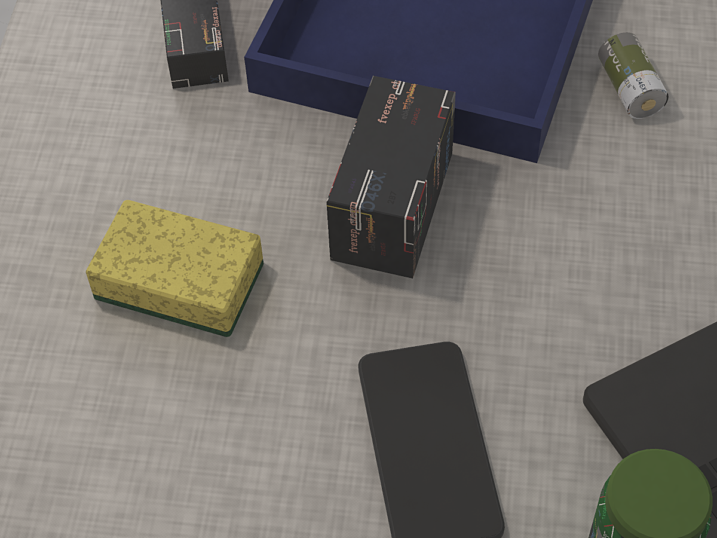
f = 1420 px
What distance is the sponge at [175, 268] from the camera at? approx. 97.8 cm
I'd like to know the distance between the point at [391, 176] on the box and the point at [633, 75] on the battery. approx. 22.6 cm
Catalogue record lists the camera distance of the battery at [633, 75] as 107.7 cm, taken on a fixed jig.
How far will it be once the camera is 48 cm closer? 59.7 cm
